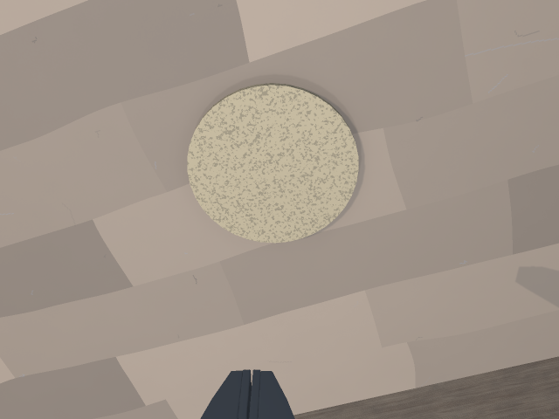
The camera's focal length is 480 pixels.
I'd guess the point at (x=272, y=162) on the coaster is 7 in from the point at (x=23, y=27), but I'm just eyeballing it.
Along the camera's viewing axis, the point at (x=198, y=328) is 12 in out.
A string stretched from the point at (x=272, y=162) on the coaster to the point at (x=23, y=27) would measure 5 in.
